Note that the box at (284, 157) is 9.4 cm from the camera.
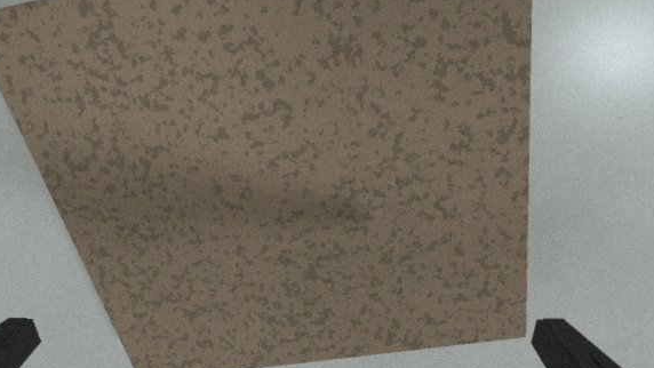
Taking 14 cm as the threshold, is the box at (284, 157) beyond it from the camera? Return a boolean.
False
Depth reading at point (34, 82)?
8.7 cm
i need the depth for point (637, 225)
12.5 cm
